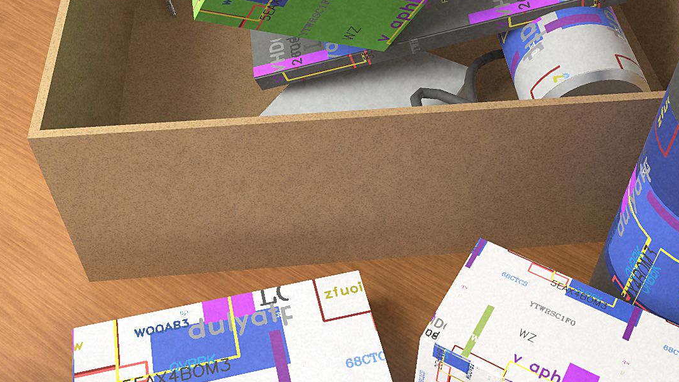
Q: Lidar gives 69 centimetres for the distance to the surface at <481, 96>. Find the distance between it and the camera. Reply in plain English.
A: It's 69 centimetres, as stated.
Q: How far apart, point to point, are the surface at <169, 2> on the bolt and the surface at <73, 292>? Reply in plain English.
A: Straight line: 32.7 centimetres.
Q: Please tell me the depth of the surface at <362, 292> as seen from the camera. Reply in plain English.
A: 52.4 centimetres.
